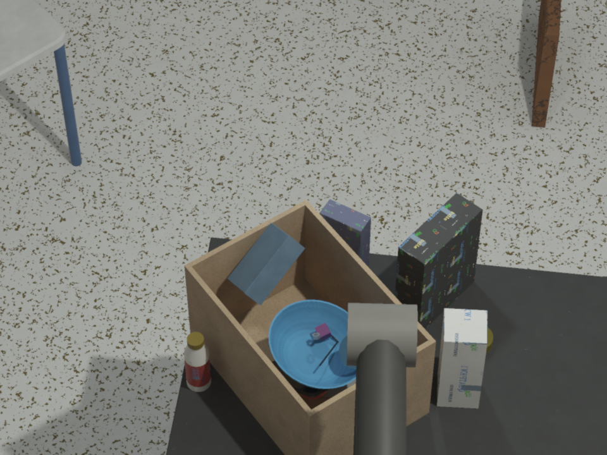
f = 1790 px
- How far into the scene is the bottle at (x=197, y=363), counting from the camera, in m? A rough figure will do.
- 3.1 metres
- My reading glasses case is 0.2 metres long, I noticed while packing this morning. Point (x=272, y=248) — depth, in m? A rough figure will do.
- 3.1 metres
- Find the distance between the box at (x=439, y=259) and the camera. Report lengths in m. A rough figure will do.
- 3.2 metres
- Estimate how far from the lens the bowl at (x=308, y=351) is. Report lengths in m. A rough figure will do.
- 3.1 metres
